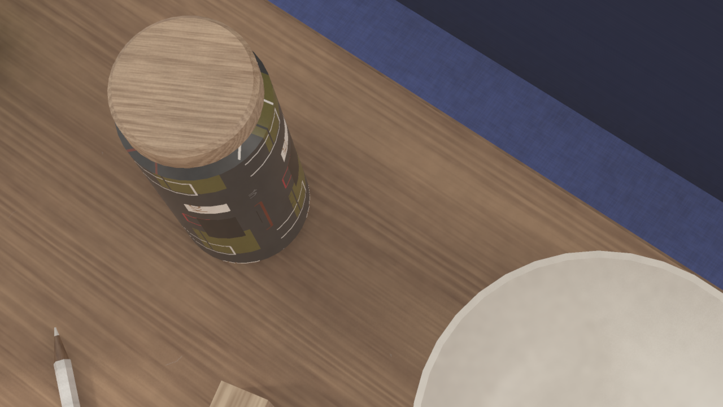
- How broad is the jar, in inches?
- 2.4 inches
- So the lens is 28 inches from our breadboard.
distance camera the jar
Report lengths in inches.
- 17.7 inches
